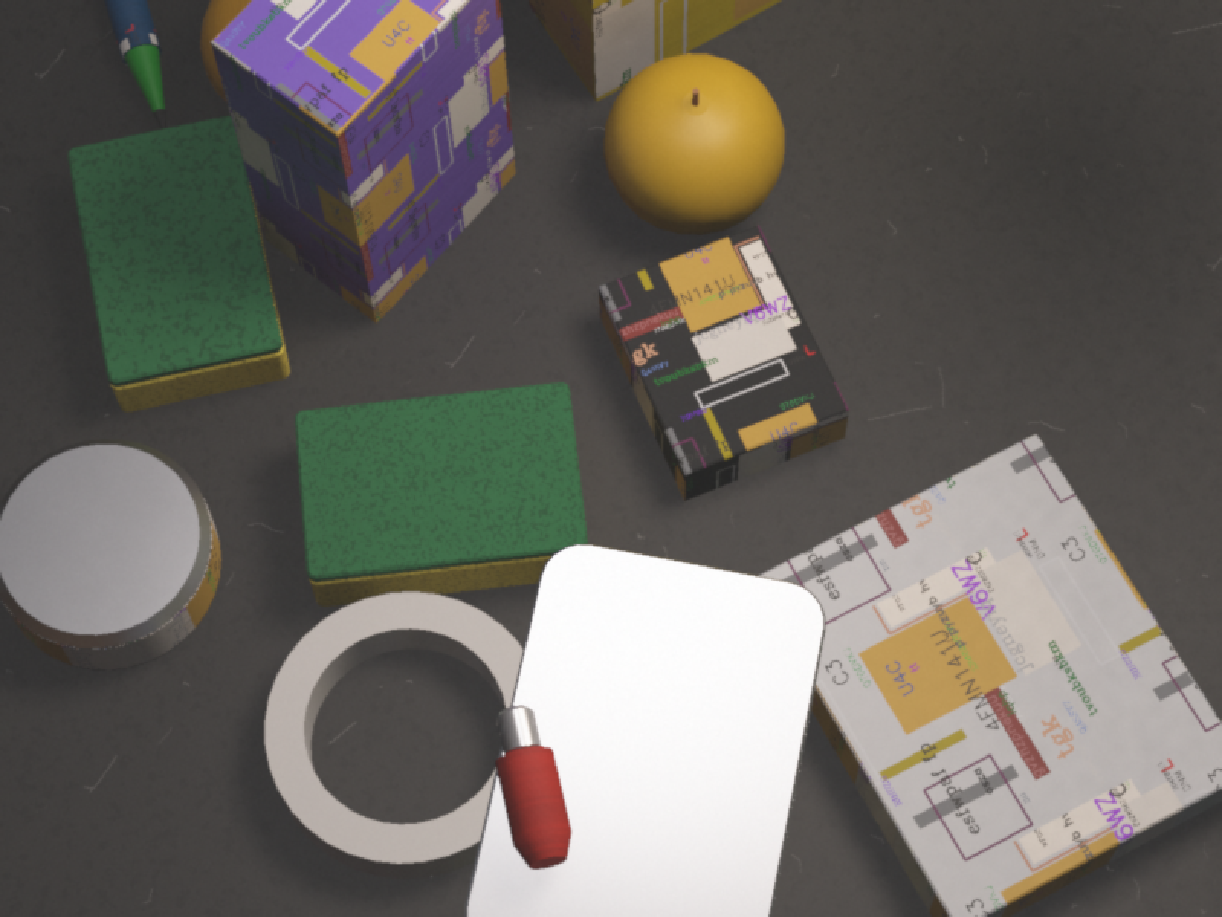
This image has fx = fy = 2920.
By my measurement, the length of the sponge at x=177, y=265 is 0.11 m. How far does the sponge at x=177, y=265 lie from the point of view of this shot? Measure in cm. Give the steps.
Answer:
Real span ≈ 11.0 cm (from the question)
Edges: (148, 131), (203, 395)
Apparent span = √((203 − 148)² + (395 − 131)²) = 270 px
Distance from the camera = focal length × real span / apparent span = 2920 × 11.0 / 270 = 119.0 cm
